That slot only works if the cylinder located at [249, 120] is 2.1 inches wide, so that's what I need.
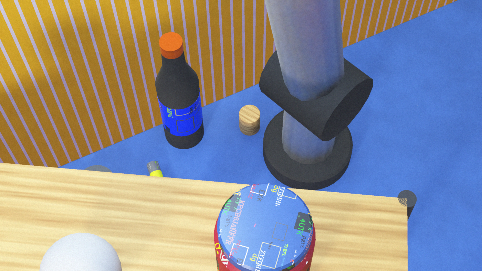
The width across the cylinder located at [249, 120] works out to 1.2 inches.
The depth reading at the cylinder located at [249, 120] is 44.2 inches.
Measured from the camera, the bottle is 40.1 inches away.
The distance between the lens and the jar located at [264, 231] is 24 inches.
